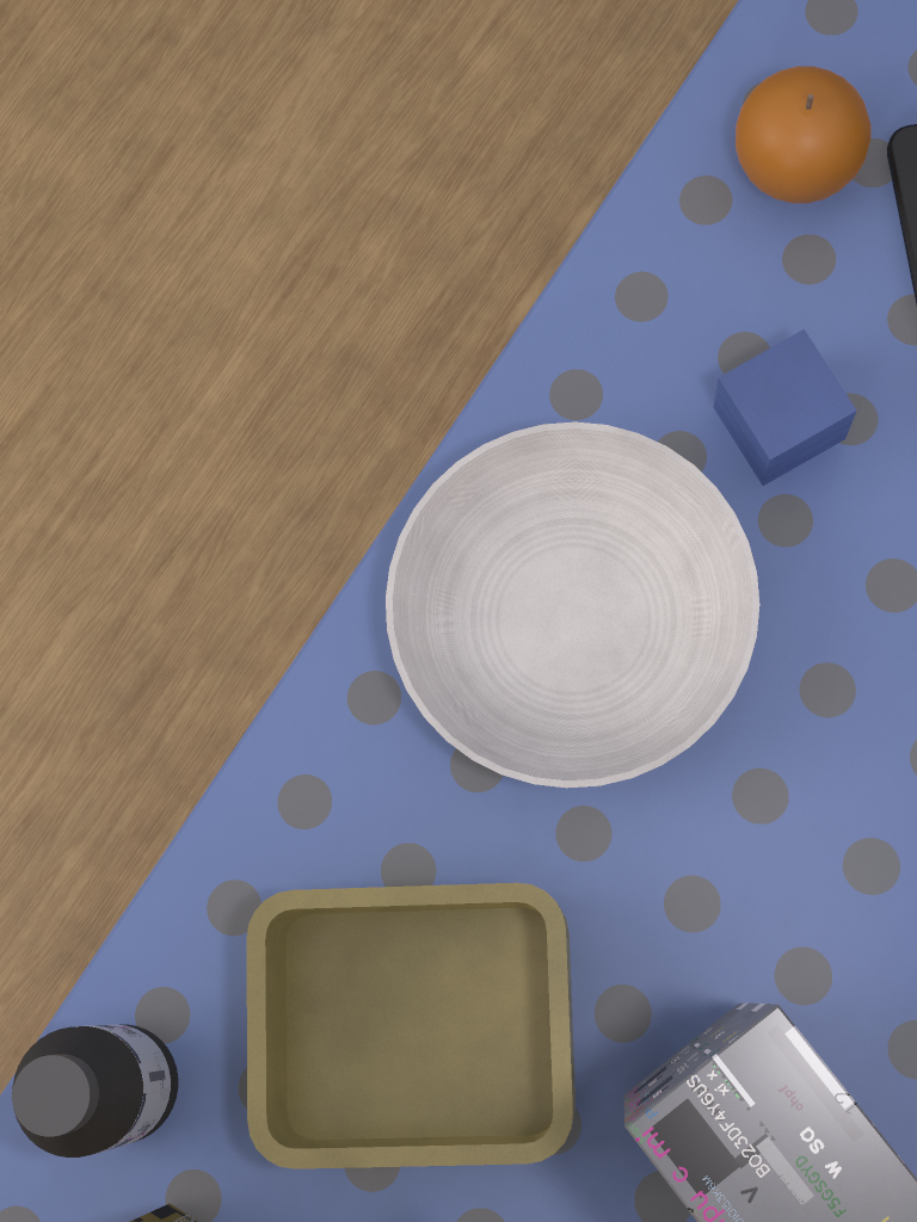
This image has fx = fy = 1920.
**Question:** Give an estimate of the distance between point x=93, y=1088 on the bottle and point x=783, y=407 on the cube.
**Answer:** 396 millimeters.

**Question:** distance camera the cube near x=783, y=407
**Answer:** 818 millimeters.

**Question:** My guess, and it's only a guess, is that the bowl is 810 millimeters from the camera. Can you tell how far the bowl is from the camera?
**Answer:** 848 millimeters.

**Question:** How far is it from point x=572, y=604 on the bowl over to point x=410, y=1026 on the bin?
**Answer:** 196 millimeters.

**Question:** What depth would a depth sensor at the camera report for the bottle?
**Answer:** 730 millimeters.

